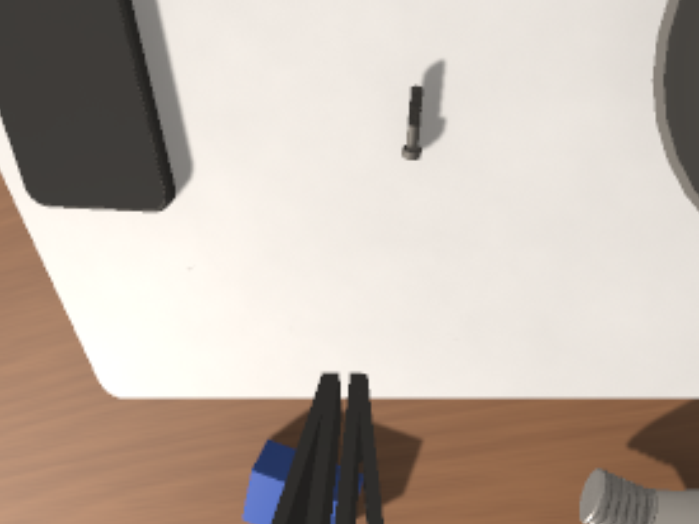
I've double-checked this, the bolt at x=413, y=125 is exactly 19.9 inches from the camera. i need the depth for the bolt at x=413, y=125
19.9 inches.
